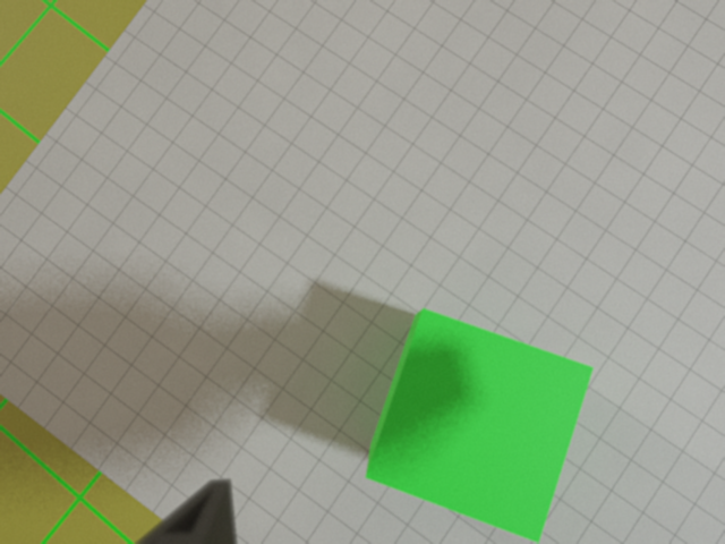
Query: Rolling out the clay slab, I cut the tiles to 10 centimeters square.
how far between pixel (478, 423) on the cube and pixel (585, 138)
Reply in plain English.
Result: The straight-line distance between pixel (478, 423) on the cube and pixel (585, 138) is 11.5 centimeters.
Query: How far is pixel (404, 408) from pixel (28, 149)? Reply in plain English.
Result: The straight-line distance between pixel (404, 408) and pixel (28, 149) is 17.2 centimeters.
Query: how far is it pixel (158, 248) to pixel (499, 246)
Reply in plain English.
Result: Between pixel (158, 248) and pixel (499, 246), the distance is 12.3 centimeters.
